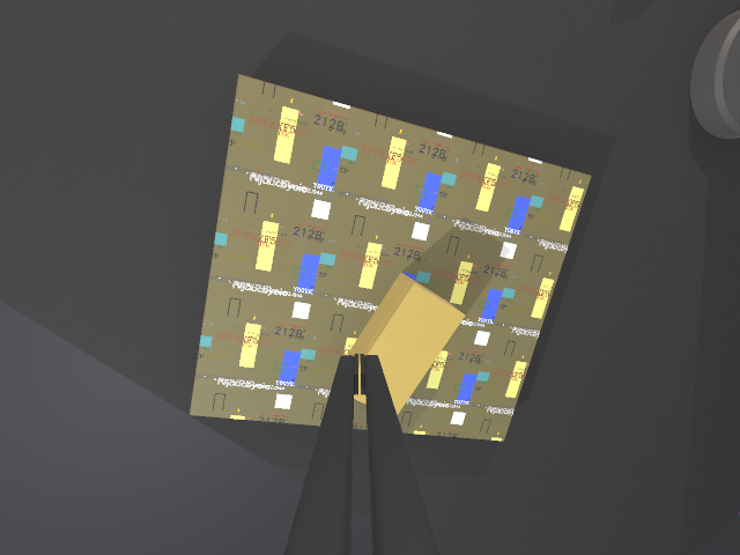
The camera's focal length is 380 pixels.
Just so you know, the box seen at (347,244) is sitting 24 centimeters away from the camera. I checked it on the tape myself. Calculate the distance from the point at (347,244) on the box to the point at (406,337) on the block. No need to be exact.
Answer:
7 centimeters
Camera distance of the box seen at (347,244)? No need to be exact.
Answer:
24 centimeters
